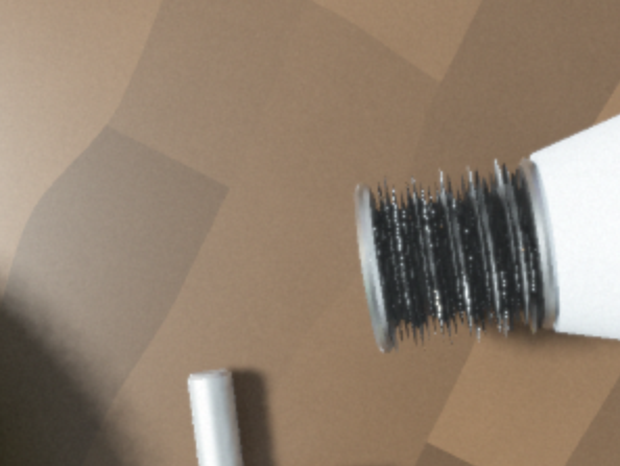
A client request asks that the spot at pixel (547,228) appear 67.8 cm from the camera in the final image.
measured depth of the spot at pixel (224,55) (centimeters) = 16.7
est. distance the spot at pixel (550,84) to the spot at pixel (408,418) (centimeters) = 6.1
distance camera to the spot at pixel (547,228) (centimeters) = 12.7
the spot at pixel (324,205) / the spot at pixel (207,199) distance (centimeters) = 2
